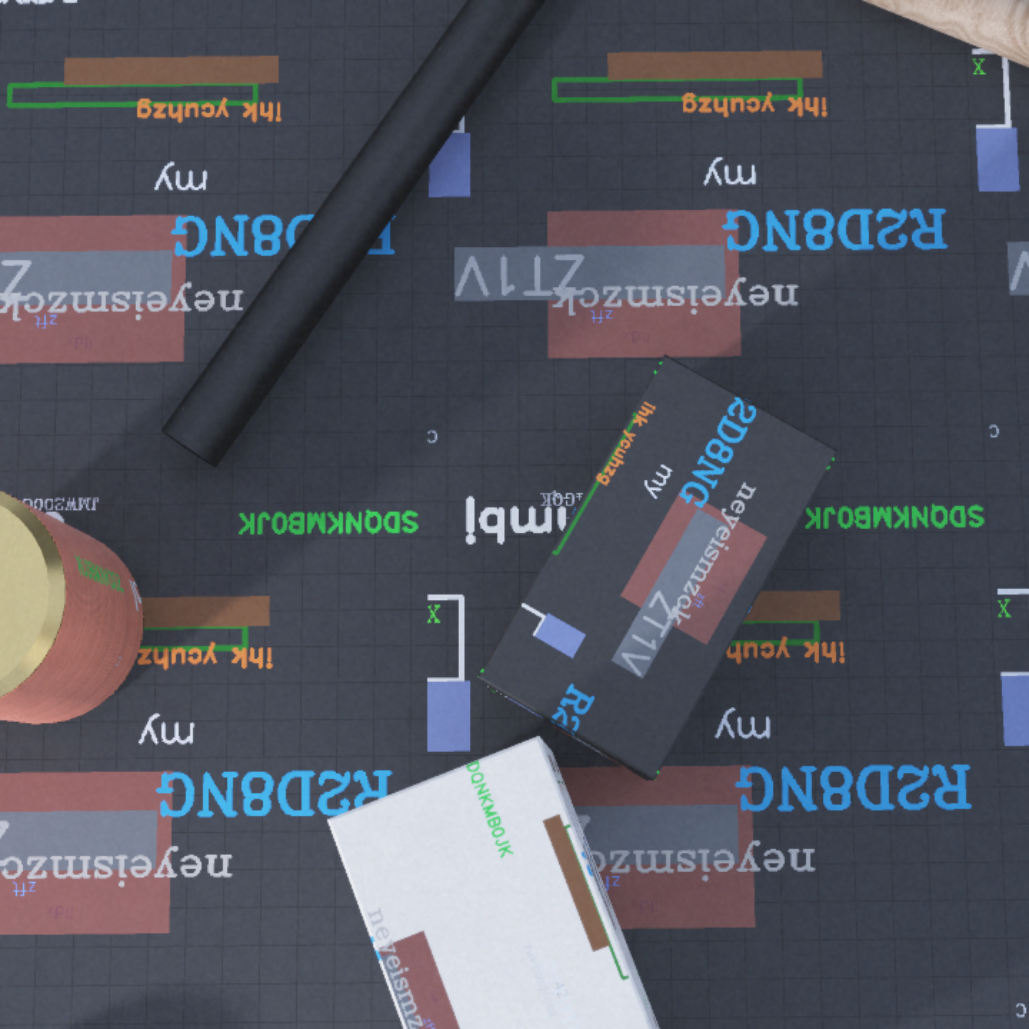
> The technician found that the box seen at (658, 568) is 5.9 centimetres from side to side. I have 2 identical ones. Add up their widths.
11.8 centimetres
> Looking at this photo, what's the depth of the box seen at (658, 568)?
52.1 centimetres
